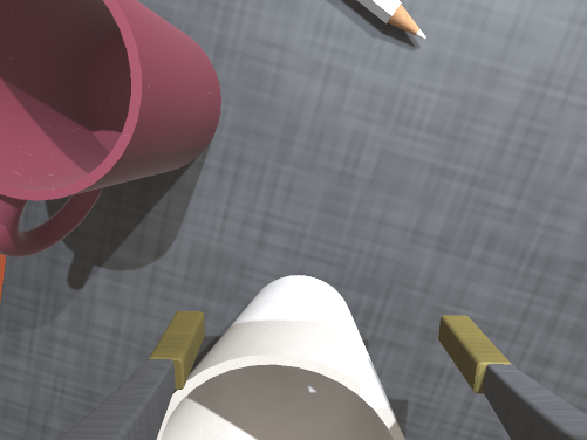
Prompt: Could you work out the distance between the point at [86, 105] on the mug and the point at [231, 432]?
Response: 0.162 m.

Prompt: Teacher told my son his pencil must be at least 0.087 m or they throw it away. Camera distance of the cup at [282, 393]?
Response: 0.199 m.

